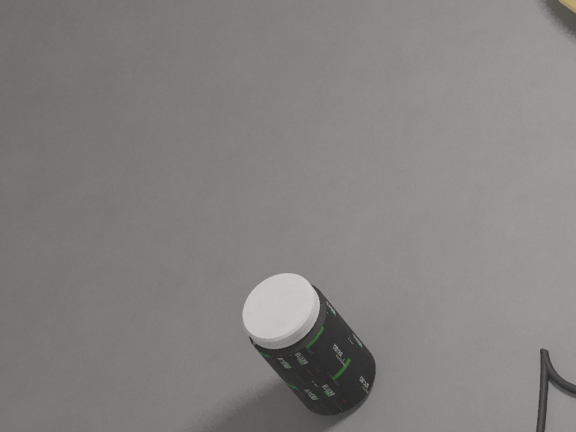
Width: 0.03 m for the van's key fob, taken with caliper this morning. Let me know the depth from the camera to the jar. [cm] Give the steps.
Actual size ≈ 6.7 cm
Opposite edges: (275, 371), (340, 317)
Size in pixels = sqrt((340 - 275)^2 + (371 - 317)^2) = 85 px
Focal length ≈ 4050 px
Distance from the camera = focal length * actual size / size in pixels = 4050 * 6.7 / 85 = 319.2 cm
